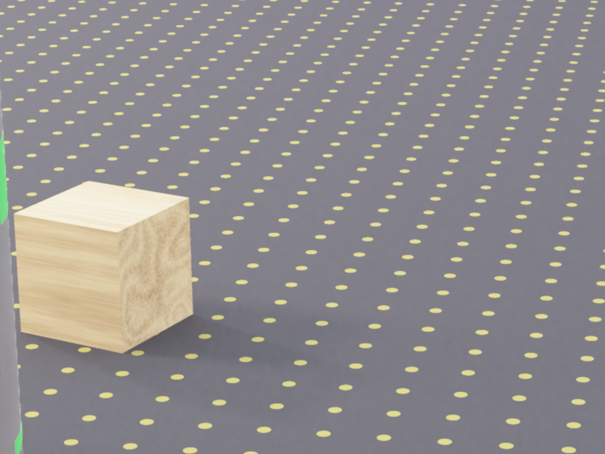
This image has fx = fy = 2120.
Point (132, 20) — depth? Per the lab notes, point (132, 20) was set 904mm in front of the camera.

The z-distance from the camera to point (132, 20) is 904mm.

